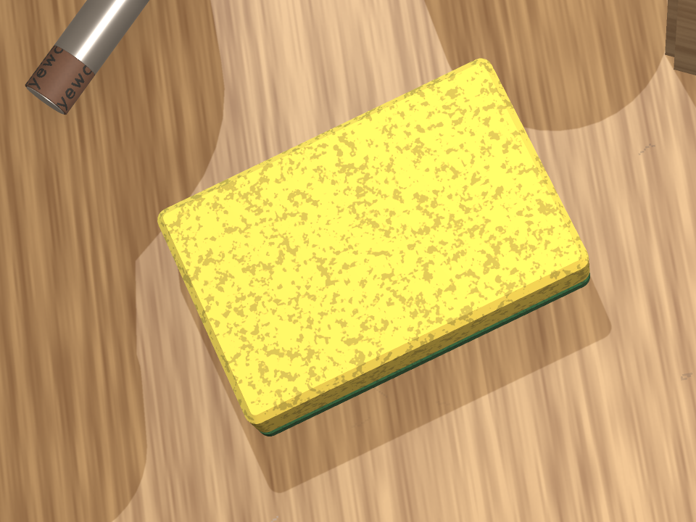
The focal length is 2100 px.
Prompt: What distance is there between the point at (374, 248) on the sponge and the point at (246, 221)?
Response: 3.5 cm

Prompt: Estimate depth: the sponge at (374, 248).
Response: 55.6 cm

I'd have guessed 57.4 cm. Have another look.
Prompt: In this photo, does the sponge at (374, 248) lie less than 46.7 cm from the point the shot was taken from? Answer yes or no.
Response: no

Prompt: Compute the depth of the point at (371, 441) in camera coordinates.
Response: 56.9 cm

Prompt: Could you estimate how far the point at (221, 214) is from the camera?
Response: 56.3 cm

